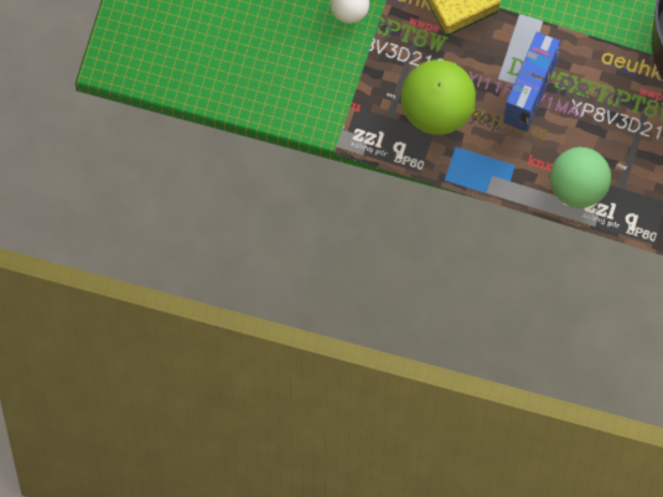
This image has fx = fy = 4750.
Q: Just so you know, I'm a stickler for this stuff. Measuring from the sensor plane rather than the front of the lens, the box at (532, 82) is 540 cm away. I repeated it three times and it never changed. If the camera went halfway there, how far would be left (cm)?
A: 270 cm
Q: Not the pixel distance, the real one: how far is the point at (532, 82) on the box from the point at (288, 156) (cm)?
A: 86 cm
